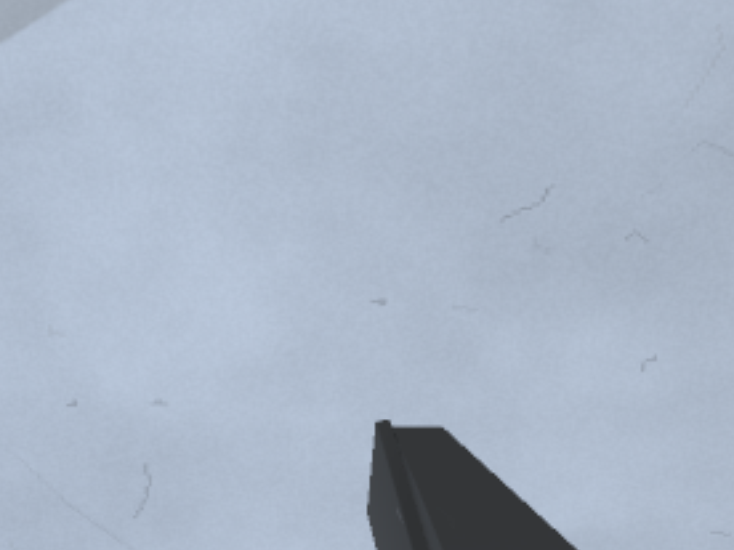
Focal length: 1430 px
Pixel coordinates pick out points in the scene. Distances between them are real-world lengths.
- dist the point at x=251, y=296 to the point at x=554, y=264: 47 mm
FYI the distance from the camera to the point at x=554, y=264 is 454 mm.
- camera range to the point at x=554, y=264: 454 mm
